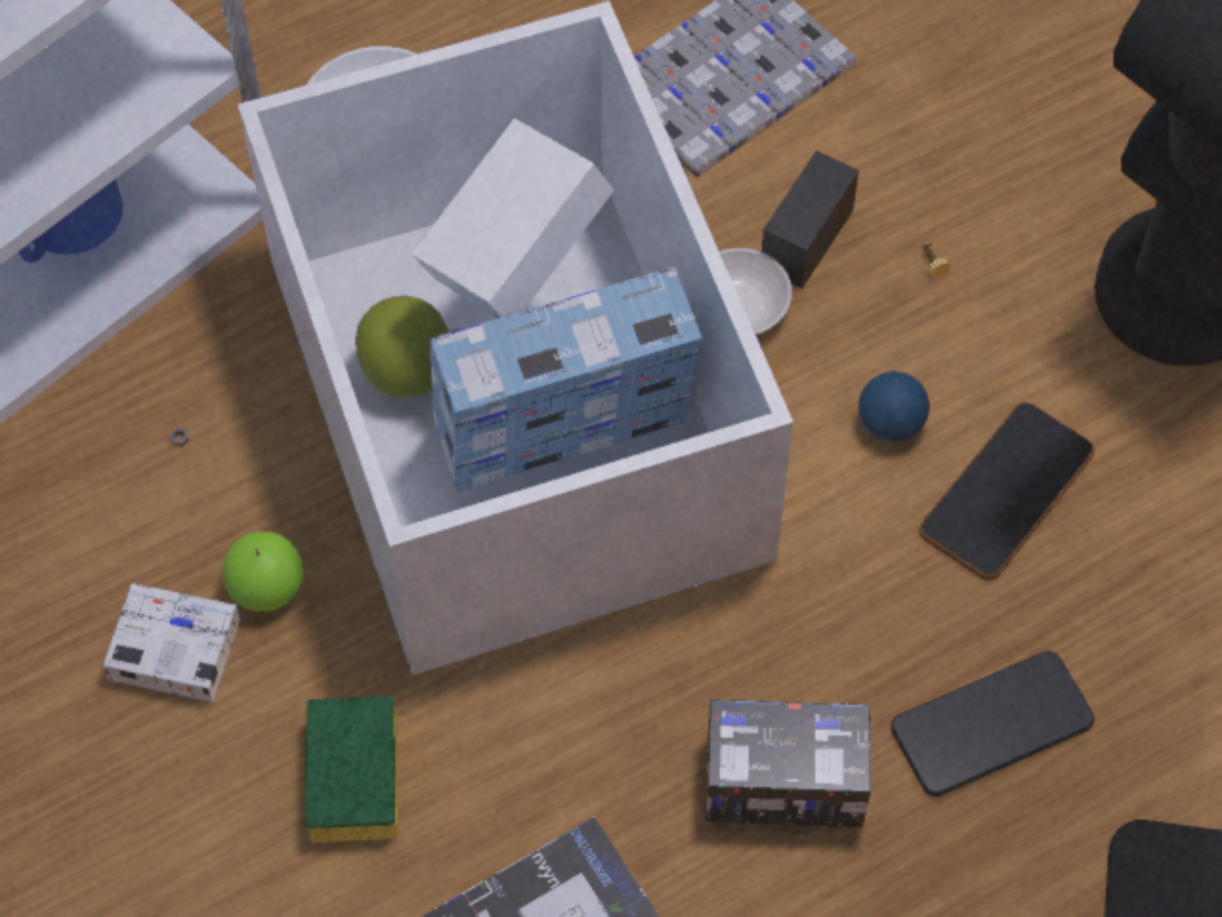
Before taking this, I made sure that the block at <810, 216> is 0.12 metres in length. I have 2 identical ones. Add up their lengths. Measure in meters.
0.24

